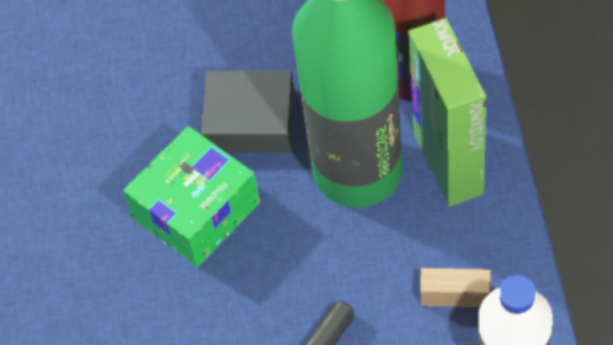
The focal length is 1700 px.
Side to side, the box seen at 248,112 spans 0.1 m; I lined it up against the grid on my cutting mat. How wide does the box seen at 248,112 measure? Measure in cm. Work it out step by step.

Real size = 10.0 cm (as stated)
There's nothing to calculate: the width is 10.0 cm.
